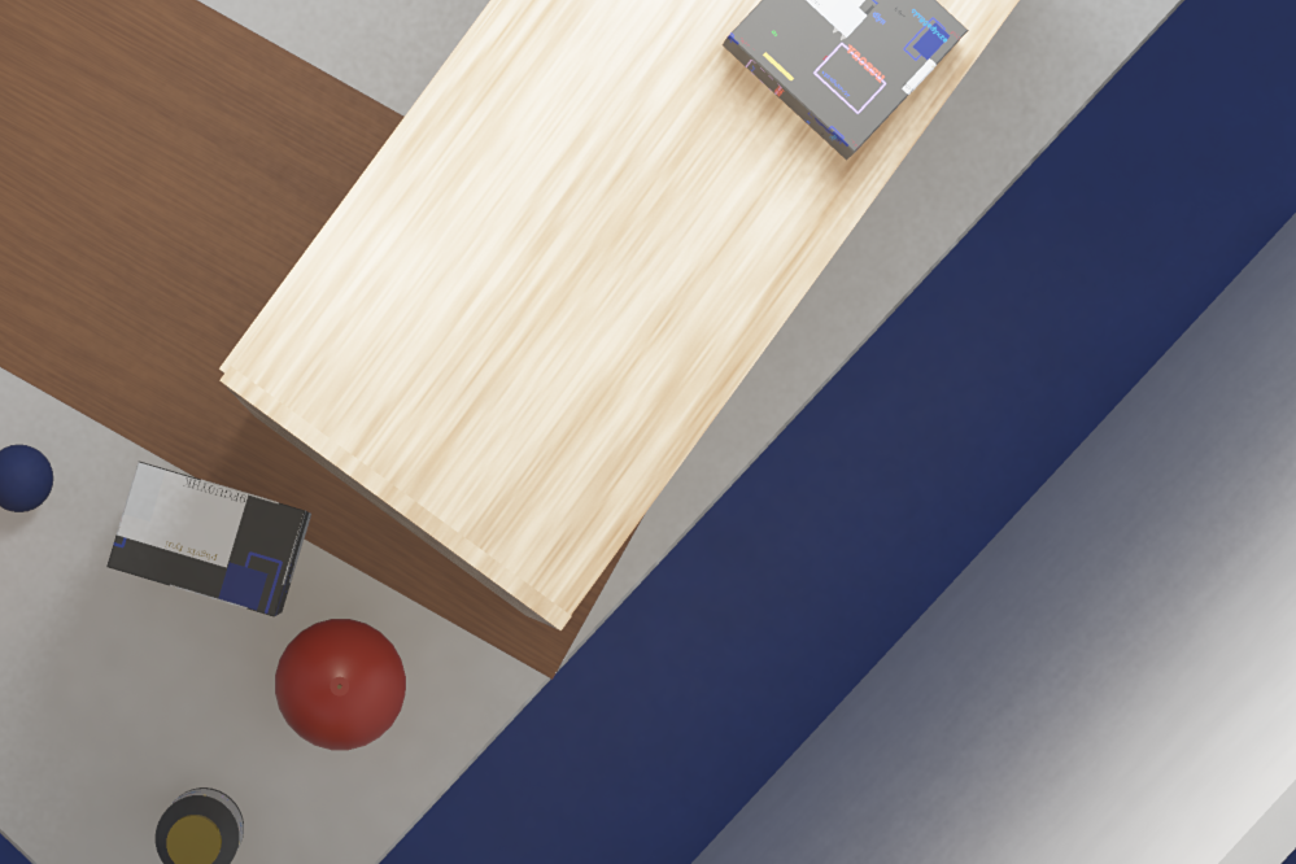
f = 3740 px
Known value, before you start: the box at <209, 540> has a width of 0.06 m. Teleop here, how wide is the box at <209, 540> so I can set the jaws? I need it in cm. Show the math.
Actual span ≈ 6.0 cm (from the question)
Answer: 6.0 cm
